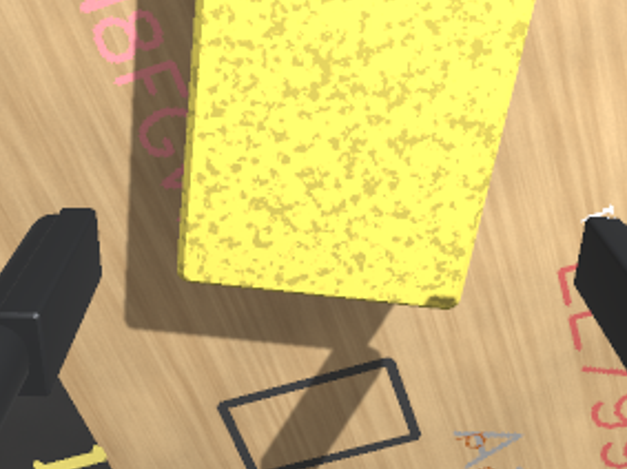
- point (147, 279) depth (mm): 235
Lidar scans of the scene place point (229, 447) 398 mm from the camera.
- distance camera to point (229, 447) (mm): 398
